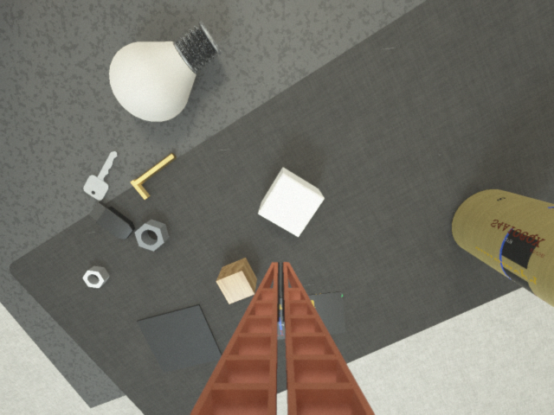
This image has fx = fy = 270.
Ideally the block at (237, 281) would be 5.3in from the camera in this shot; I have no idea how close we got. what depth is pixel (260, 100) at I'd say 9.4in.
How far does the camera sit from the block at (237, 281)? The camera is 10.2in from the block at (237, 281).
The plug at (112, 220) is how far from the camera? That's 10.4in.
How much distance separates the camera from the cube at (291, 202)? Depth: 8.8in.
